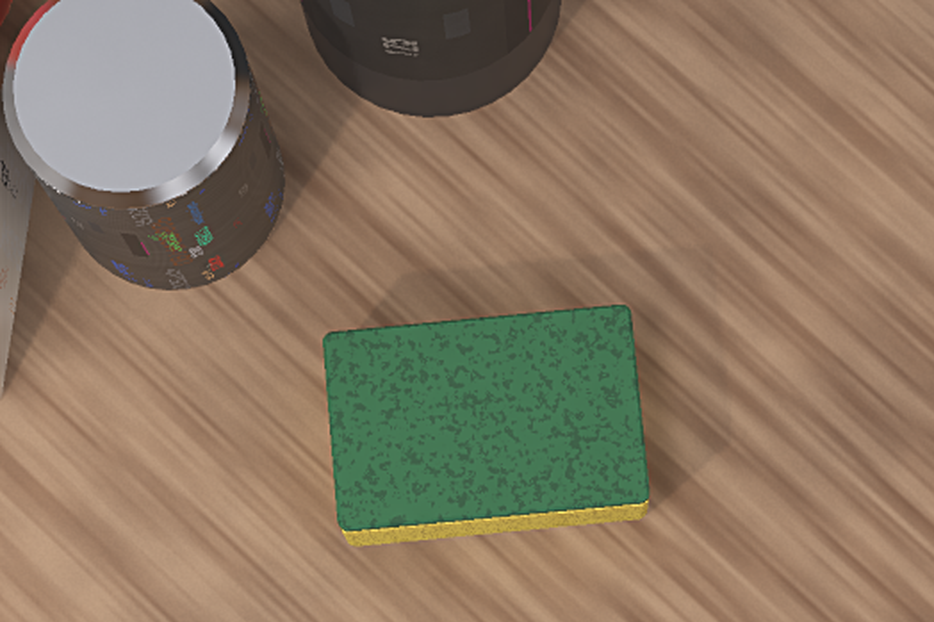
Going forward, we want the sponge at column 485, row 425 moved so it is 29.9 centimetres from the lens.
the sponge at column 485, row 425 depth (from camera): 89.1 centimetres
